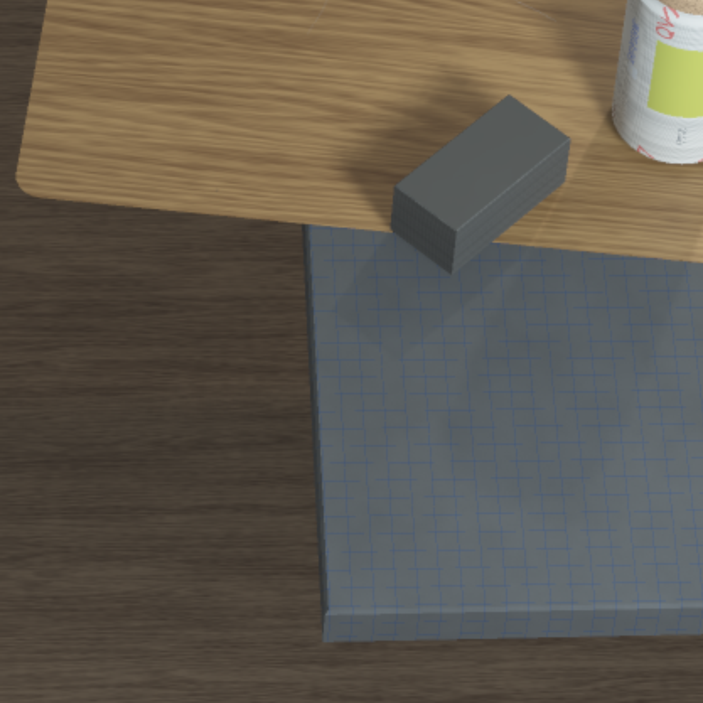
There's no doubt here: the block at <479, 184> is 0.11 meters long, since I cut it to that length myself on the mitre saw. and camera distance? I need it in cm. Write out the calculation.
Real size = 11.0 cm (your figure)
Edges: (408, 242), (551, 124)
Apparent size = sqrt((551 - 408)^2 + (242 - 124)^2) = 185 px
Focal length ≈ 4700 px
Depth = focal length * real size / apparent size = 4700 * 11.0 / 185 = 279.5 cm
